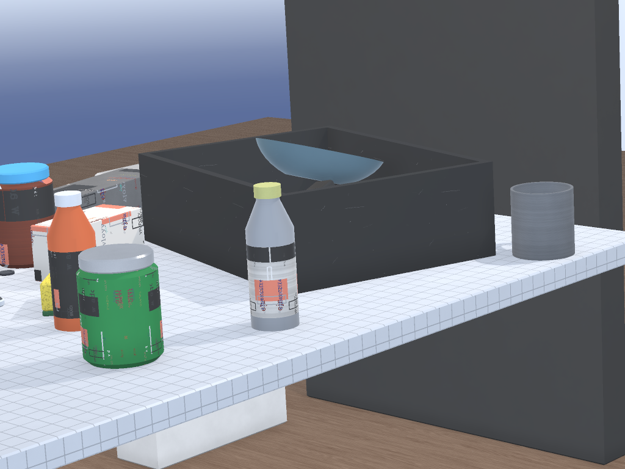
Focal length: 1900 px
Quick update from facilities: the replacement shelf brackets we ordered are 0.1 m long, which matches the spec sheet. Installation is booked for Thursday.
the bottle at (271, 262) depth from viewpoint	2.07 m
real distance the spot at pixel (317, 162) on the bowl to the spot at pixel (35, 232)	0.37 m
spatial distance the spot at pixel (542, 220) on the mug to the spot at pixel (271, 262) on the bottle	0.42 m
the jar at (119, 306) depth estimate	1.96 m
